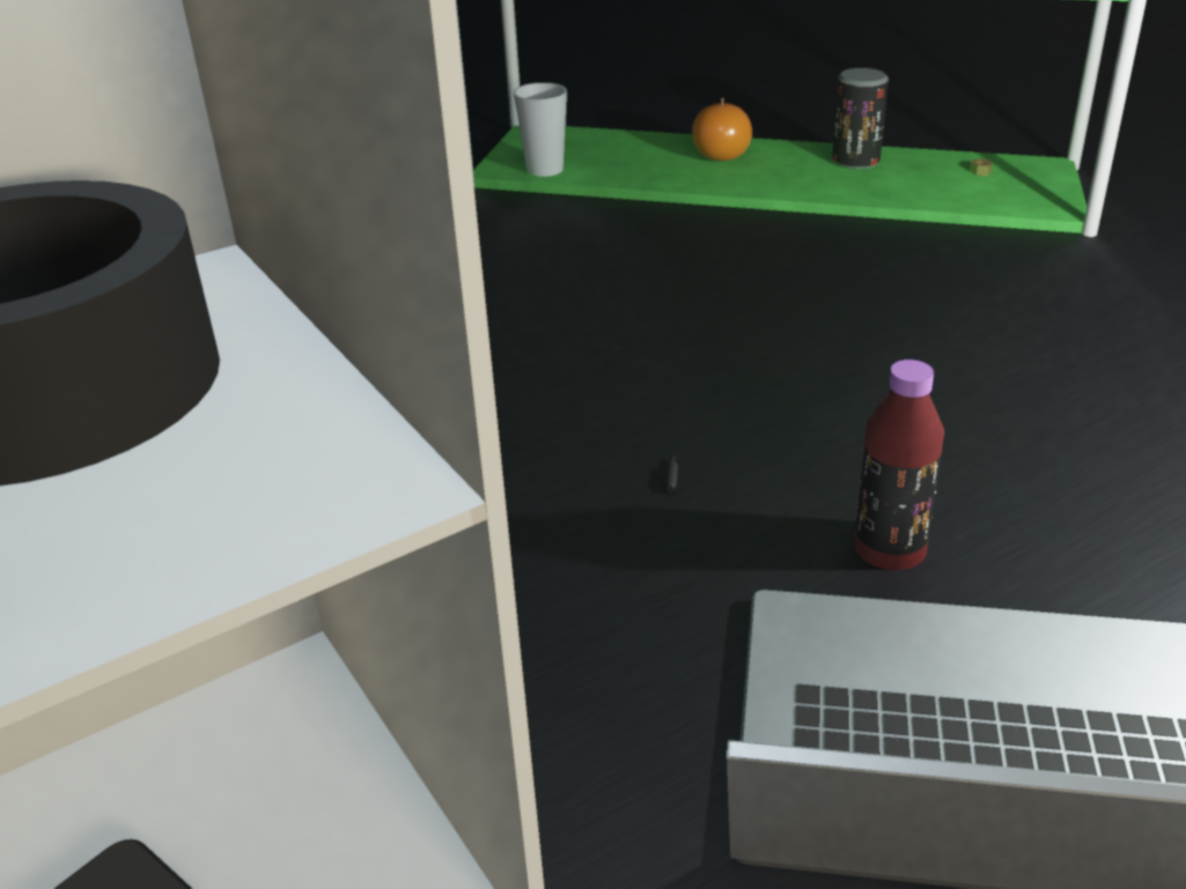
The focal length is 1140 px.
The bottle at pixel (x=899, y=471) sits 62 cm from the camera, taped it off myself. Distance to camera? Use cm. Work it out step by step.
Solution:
Distance from the camera = 62.0 cm, as given
Answer: 62.0 cm
